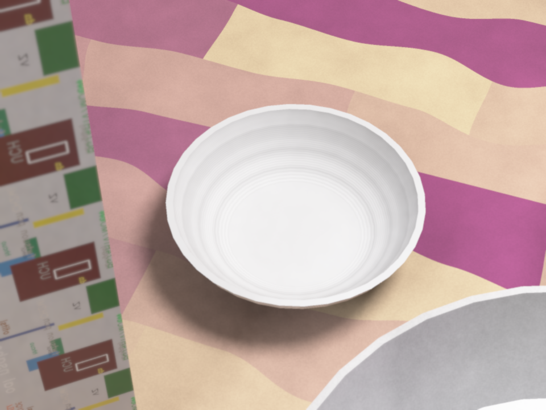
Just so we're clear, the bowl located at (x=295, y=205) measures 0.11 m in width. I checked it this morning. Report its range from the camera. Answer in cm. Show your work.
Real span ~ 11.0 cm (from the question)
Endpoints: (166, 206), (425, 206)
Span in pixels = 425 - 166 = 259 px
Focal length ~ 1200 px
Depth = focal length * real span / span in pixels = 1200 * 11.0 / 259 = 51.0 cm
